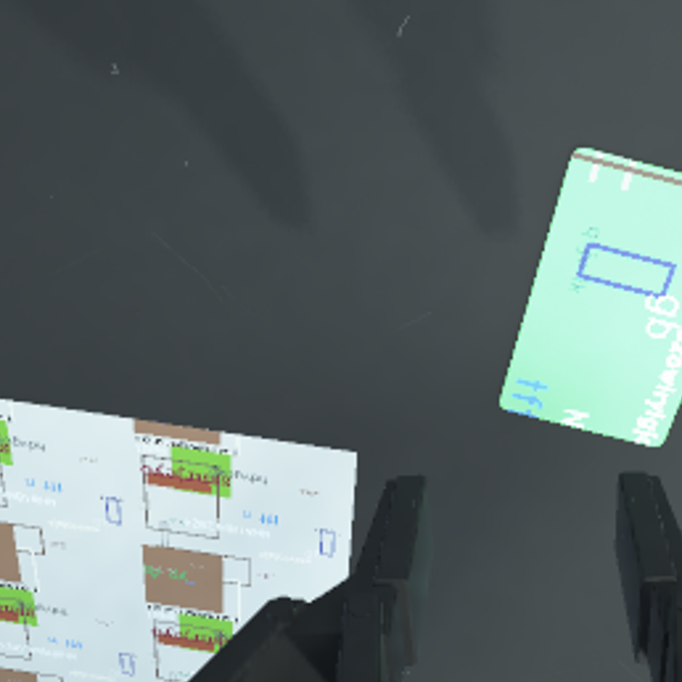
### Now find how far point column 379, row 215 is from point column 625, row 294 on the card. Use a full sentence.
Taking depth into account, point column 625, row 294 on the card and point column 379, row 215 are 0.075 metres apart.

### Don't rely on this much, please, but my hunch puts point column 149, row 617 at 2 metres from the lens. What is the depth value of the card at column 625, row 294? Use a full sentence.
The camera sees the card at column 625, row 294 at a depth of 0.188 metres.

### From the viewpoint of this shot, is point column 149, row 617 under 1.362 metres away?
Yes

